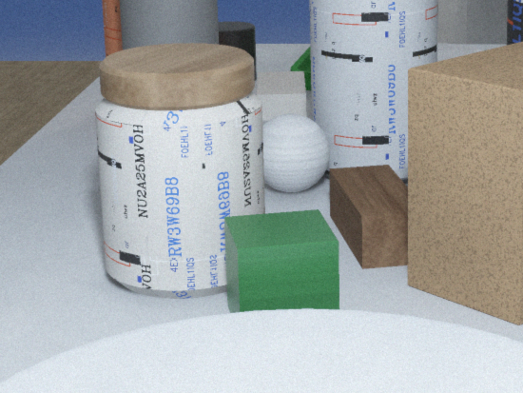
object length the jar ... 10.8 centimetres
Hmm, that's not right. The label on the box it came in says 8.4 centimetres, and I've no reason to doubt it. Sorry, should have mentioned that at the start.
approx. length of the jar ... 8.4 centimetres
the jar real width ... 5.2 centimetres
